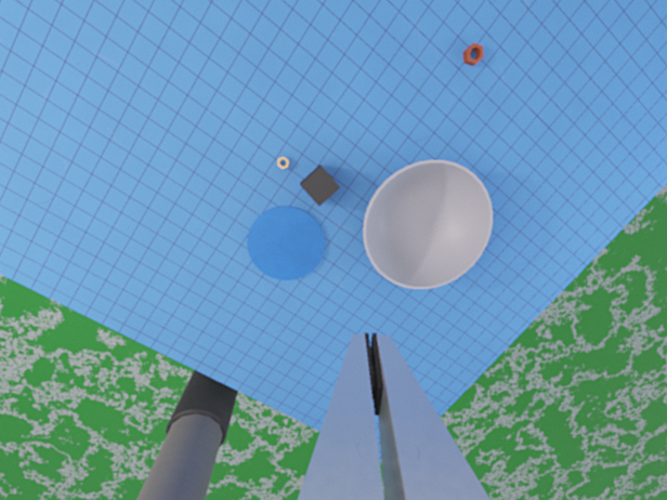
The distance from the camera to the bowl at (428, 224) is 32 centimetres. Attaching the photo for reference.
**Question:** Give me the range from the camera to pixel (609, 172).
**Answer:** 32.5 centimetres

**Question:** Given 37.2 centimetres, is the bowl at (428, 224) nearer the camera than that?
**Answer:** yes

